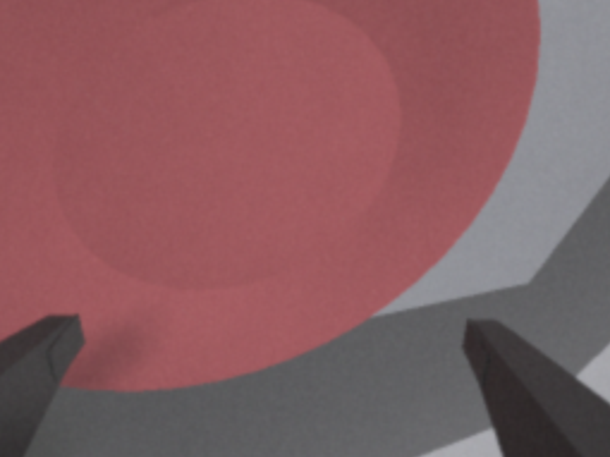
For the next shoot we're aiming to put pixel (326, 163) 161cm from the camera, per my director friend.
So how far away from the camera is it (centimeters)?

about 19cm

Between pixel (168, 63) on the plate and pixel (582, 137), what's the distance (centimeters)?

about 23.7cm

